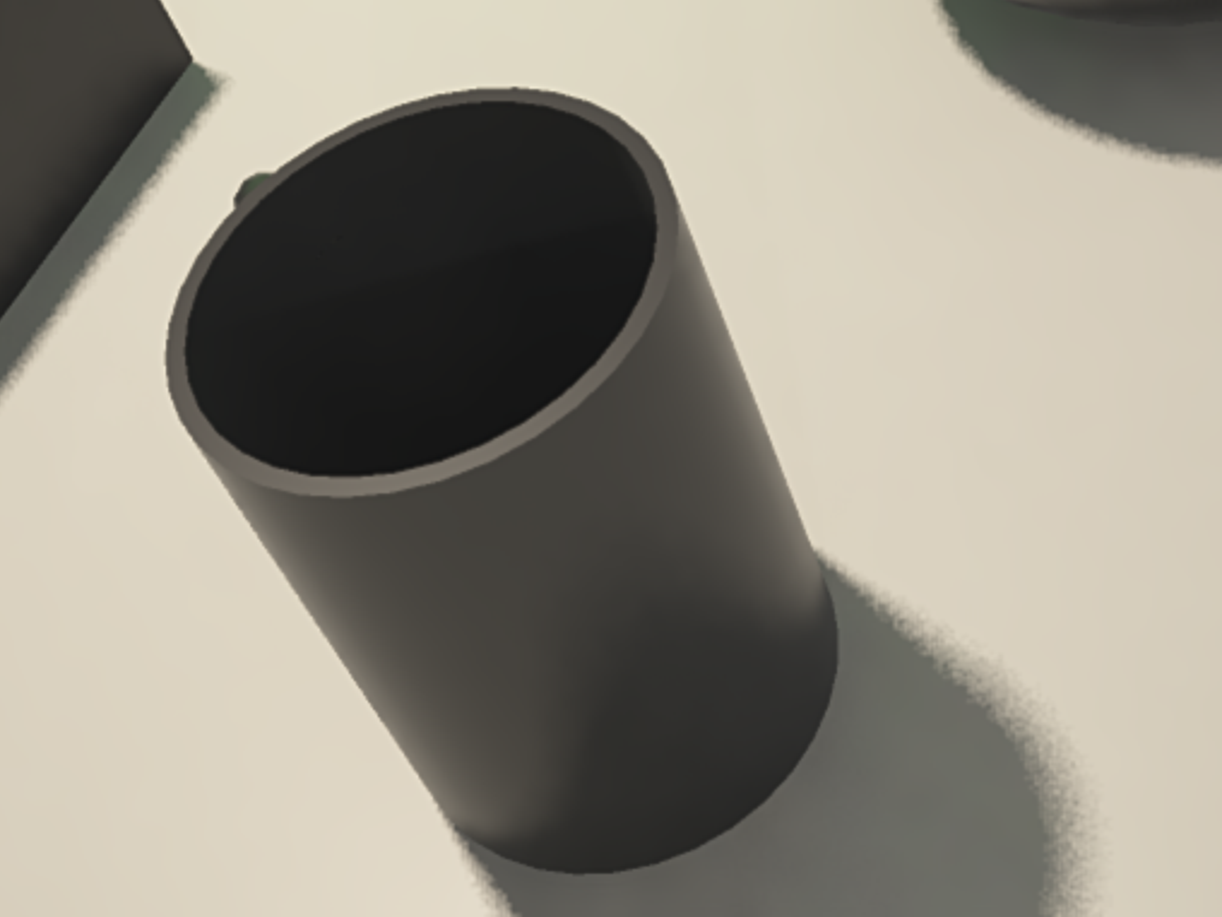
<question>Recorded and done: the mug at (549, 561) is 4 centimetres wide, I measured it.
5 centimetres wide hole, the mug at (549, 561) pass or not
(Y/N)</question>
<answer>Y.</answer>
